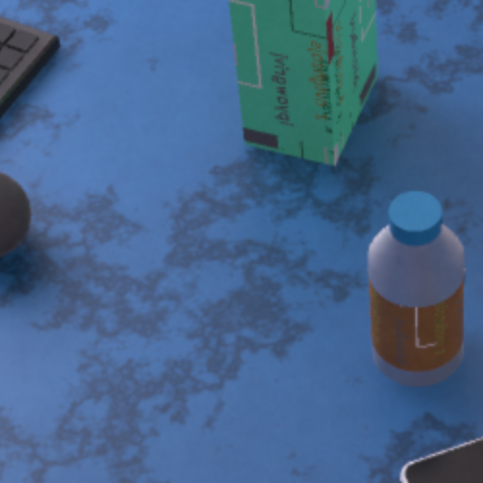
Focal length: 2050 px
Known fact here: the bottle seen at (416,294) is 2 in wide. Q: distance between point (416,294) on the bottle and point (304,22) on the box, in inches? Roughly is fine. 7 in
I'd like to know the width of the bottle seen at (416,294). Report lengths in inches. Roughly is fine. 2 in
